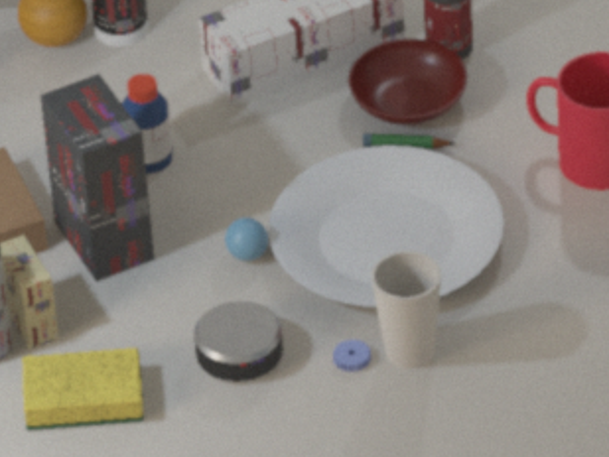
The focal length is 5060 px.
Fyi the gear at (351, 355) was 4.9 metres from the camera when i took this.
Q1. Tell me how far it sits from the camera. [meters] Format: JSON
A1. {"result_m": 4.9}

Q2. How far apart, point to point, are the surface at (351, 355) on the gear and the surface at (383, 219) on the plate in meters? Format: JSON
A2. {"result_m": 0.2}

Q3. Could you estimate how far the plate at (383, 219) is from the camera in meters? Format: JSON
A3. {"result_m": 5.05}

